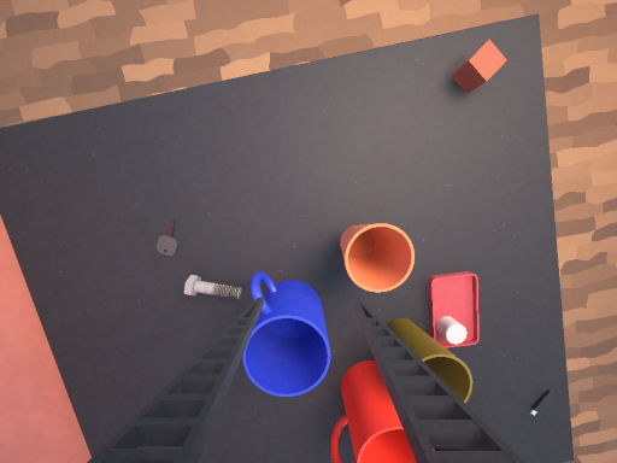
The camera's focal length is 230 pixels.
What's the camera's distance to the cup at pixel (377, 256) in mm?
302 millimeters
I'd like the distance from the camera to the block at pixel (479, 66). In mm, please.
272 millimeters
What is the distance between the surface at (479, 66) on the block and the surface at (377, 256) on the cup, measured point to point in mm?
250 millimeters
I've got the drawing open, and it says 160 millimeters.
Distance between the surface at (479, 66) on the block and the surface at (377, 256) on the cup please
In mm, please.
160 millimeters
